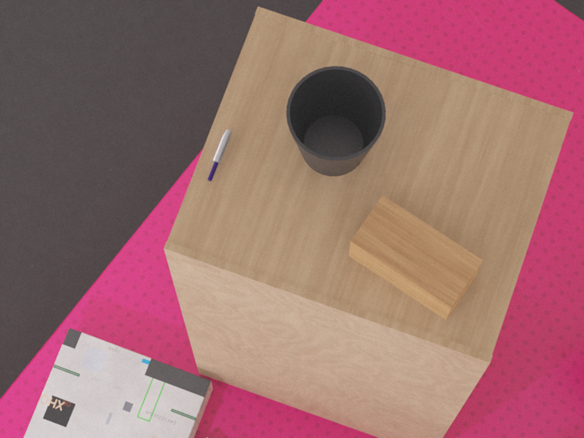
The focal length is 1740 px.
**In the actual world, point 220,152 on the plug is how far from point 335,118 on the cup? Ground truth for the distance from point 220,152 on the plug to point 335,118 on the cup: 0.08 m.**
0.08 m

